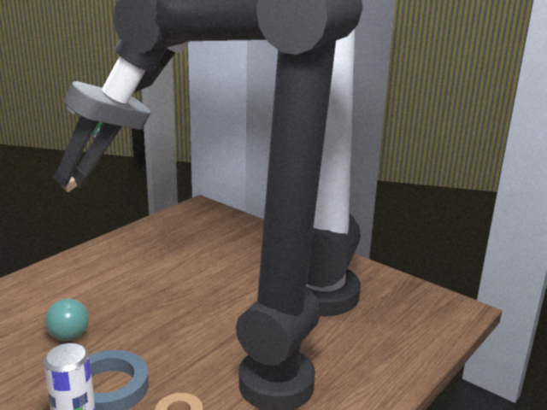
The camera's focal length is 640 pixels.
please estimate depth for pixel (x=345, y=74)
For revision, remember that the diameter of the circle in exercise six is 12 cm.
96.5 cm
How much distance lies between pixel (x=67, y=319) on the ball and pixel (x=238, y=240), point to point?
45 cm
